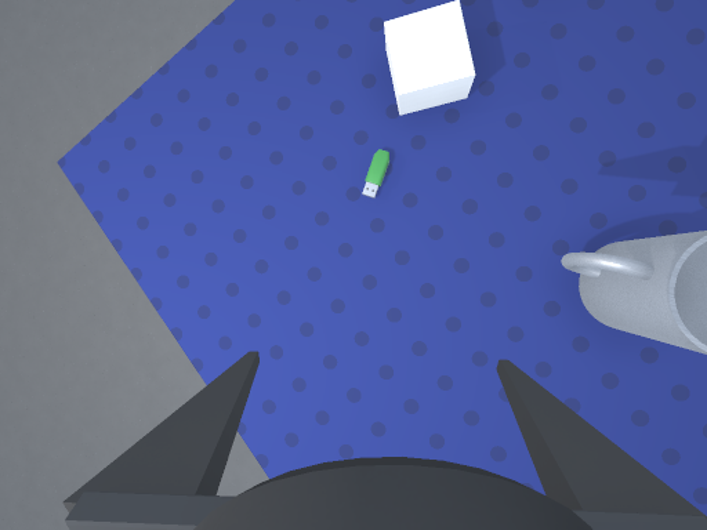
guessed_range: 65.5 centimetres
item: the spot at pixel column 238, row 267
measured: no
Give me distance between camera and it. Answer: Around 35.5 centimetres.
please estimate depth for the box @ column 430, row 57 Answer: I'd estimate 28.9 centimetres.
